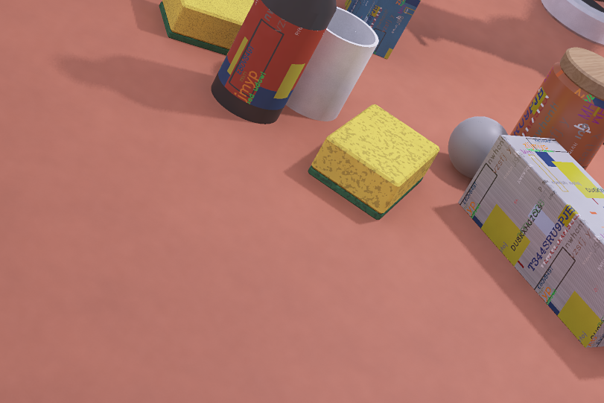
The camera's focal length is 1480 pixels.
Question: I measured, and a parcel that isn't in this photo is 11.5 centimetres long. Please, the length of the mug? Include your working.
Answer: Distance: about 129.6 cm
Edges: (308, 117), (360, 19)
Span in the image = sqrt((360 - 308)^2 + (117 - 19)^2) = 111 px
Actual span = distance * span in the image / focal length = 129.6 * 111 / 1480 = 9.7 cm
